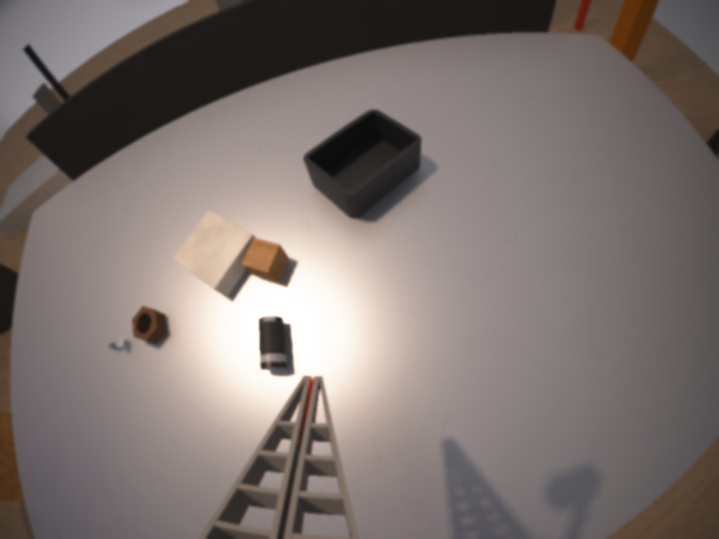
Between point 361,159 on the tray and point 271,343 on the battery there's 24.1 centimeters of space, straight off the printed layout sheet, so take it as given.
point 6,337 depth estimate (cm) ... 116.6
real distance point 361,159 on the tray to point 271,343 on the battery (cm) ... 24.1
